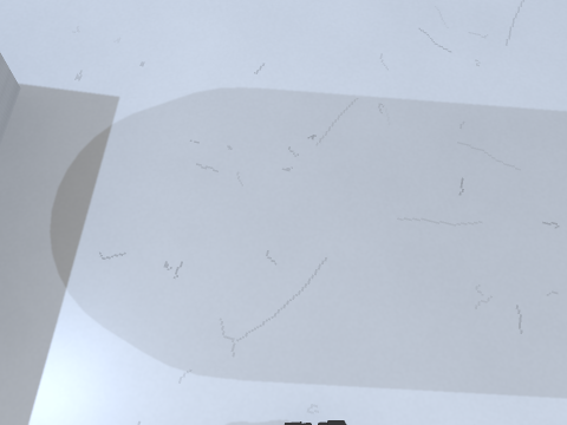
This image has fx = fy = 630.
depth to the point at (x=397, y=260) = 11.9 centimetres
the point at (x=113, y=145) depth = 12.6 centimetres
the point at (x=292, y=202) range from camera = 12.2 centimetres
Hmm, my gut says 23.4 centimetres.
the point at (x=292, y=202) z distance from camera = 12.2 centimetres
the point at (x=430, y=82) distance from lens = 13.6 centimetres
